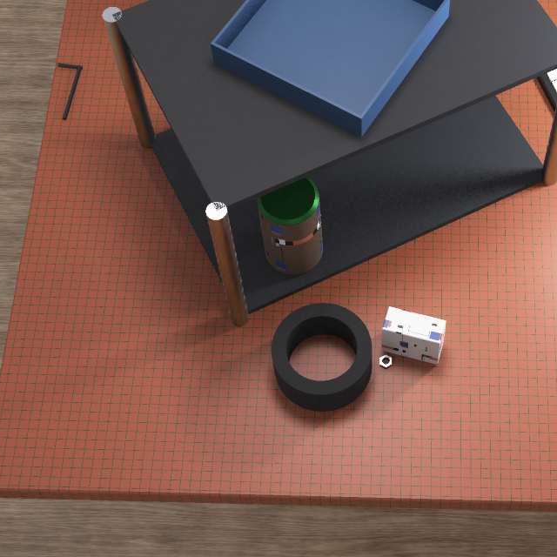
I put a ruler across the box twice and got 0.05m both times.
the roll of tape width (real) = 0.08m
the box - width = 0.05m
